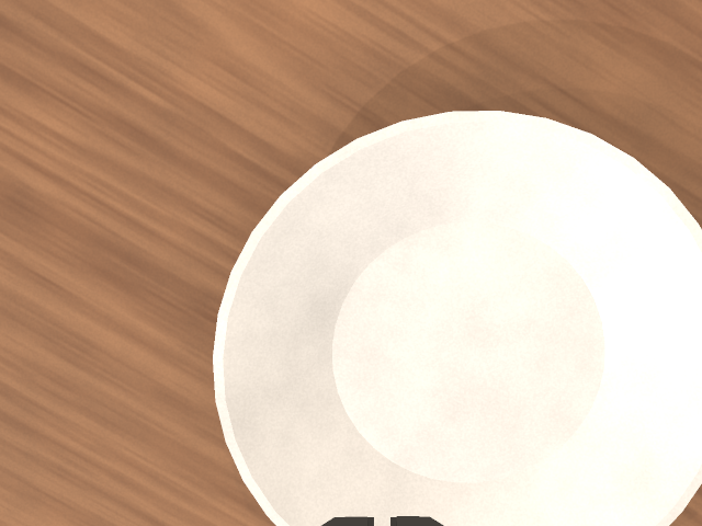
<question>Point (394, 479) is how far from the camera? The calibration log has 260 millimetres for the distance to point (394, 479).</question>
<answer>260 millimetres</answer>
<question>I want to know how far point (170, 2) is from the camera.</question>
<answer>241 millimetres</answer>
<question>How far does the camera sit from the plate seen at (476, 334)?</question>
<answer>251 millimetres</answer>
